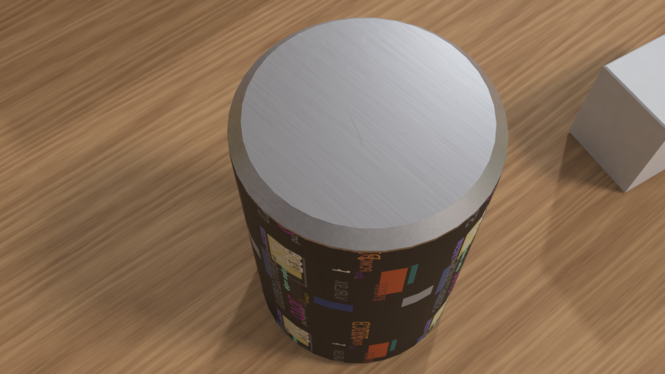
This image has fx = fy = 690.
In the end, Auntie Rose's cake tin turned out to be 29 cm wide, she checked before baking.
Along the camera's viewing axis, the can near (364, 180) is 17 cm out.
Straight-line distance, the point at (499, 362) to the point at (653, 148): 10 cm.
